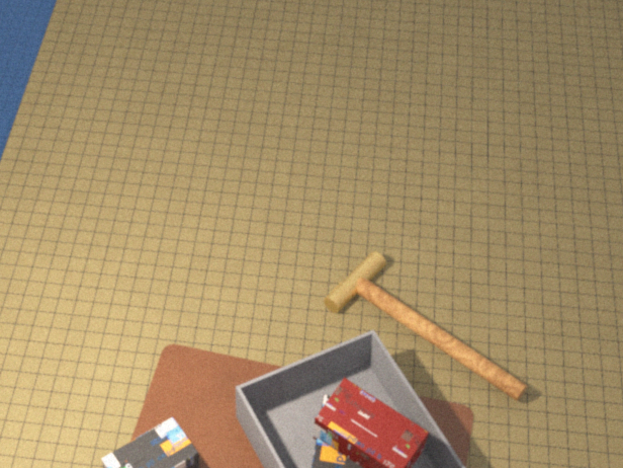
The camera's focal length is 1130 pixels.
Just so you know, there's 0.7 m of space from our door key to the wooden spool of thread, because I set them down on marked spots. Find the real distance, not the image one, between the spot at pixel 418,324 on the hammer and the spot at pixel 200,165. 0.44 m
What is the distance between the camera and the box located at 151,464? 1.37 m
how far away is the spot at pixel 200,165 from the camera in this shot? 1.75 m
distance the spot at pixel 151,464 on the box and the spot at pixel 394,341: 0.39 m
